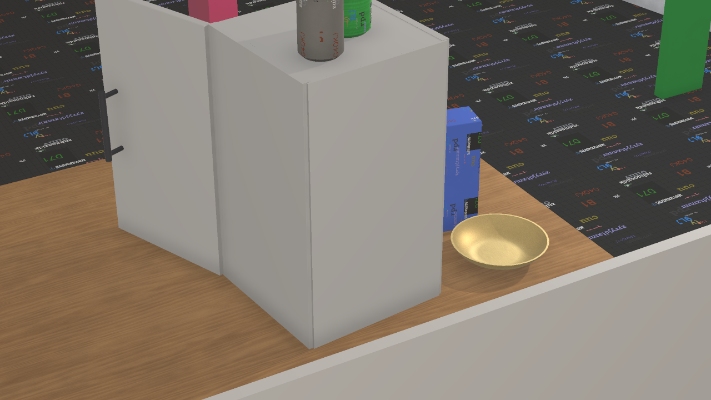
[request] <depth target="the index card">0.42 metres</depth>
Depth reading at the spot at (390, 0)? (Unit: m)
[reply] 5.32 metres
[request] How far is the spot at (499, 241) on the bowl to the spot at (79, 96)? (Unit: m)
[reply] 2.61 metres
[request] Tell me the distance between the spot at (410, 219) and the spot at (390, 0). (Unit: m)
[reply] 3.34 metres
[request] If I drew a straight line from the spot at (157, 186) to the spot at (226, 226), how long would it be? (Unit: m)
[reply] 0.15 metres
